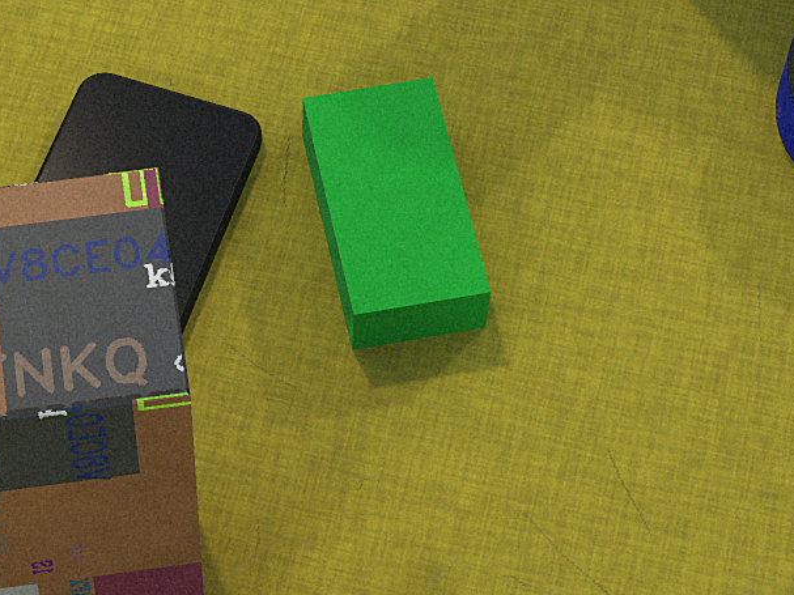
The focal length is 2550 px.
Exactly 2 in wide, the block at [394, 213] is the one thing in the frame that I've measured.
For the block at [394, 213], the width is 2 in.
